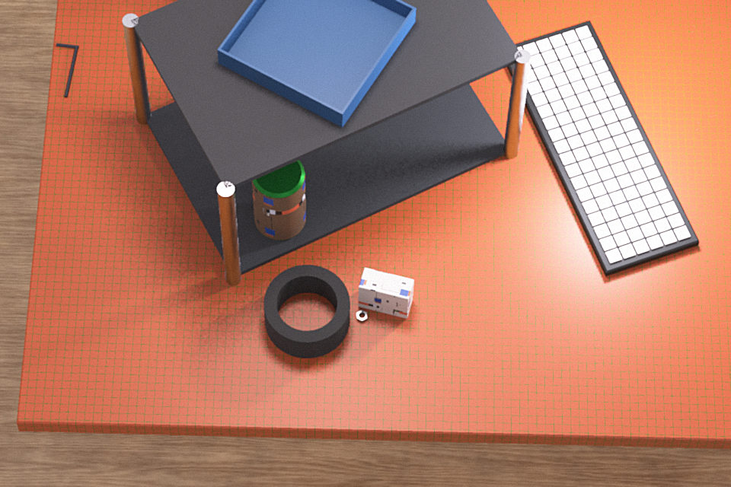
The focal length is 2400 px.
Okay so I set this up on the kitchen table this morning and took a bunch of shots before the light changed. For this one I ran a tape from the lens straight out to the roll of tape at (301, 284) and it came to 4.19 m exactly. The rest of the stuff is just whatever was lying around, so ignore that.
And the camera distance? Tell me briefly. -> Based on your figure, 4.19 m.
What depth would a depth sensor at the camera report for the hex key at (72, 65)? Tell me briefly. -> 4.42 m.
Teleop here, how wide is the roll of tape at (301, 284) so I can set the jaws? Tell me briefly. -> 0.15 m
